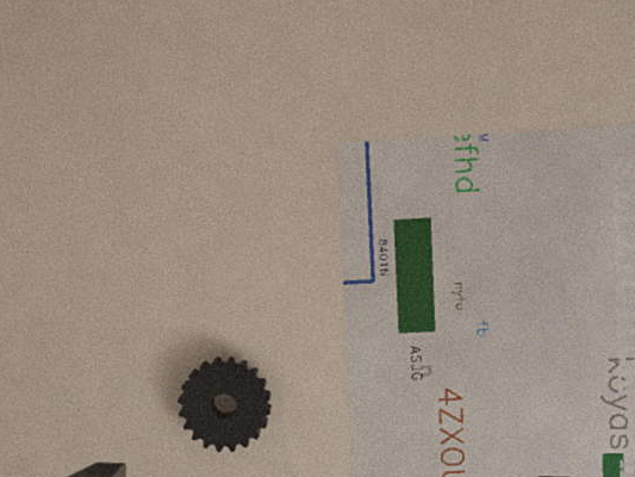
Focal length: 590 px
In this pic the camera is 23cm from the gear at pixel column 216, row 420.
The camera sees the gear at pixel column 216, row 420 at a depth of 23cm.
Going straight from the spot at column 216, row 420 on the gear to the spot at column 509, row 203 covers 14cm.
